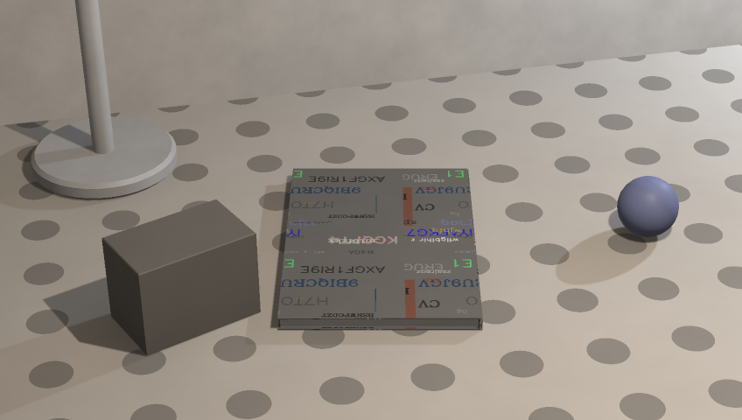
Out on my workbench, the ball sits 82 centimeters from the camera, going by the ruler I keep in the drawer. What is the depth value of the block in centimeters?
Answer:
73.9 centimeters
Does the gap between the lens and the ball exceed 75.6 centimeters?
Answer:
yep
